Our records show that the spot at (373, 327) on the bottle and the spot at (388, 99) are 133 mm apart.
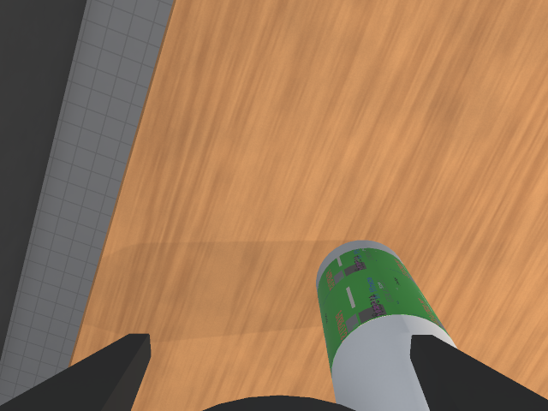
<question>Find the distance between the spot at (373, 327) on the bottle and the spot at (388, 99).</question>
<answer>The straight-line distance between the spot at (373, 327) on the bottle and the spot at (388, 99) is 133 mm.</answer>
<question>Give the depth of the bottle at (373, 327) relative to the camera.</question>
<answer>The range from the camera to the bottle at (373, 327) is 197 mm.</answer>
